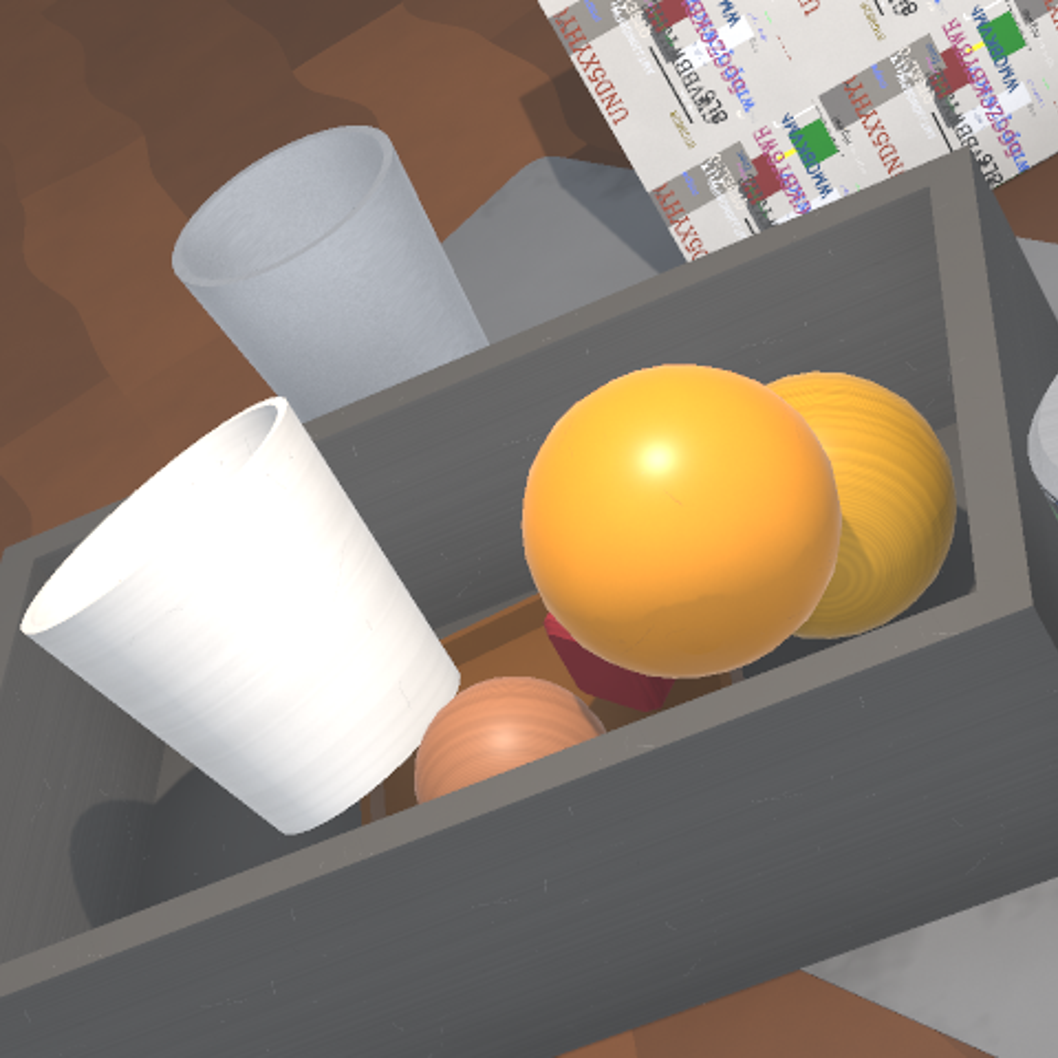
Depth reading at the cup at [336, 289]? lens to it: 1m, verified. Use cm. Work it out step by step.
Distance from the camera ≈ 100.0 cm (from the question)
Answer: 100.0 cm
